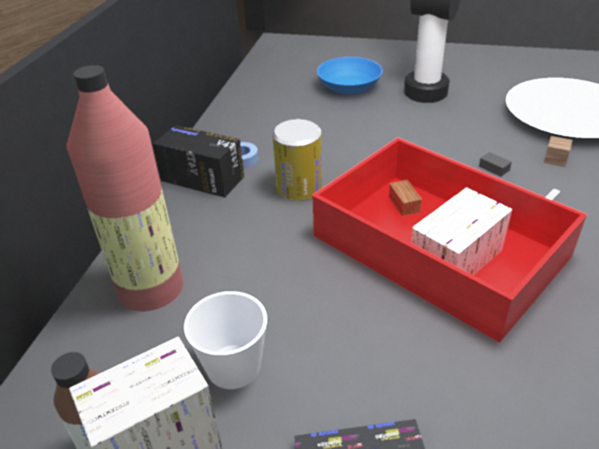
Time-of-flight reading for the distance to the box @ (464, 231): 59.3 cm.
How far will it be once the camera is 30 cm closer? 29.3 cm
